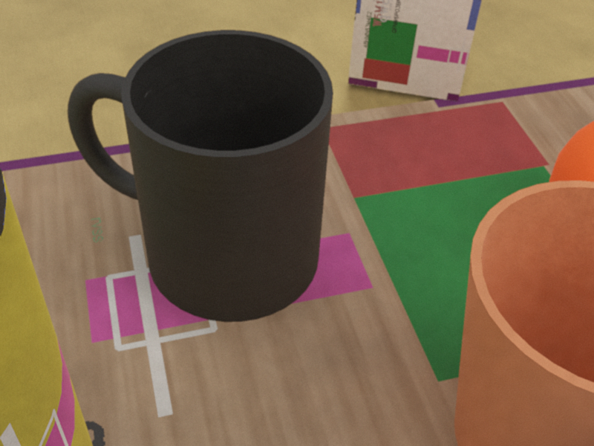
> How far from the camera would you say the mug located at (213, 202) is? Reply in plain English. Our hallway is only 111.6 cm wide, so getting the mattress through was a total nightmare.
Measured from the camera, the mug located at (213, 202) is 25.9 cm away.
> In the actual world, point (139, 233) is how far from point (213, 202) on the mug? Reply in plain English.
The Euclidean distance from point (213, 202) on the mug to point (139, 233) measures 9.2 cm.
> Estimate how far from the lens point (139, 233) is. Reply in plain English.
The camera sees point (139, 233) at a depth of 34 cm.
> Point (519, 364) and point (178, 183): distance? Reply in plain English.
Measured point to point, point (519, 364) and point (178, 183) are 12.5 cm apart.
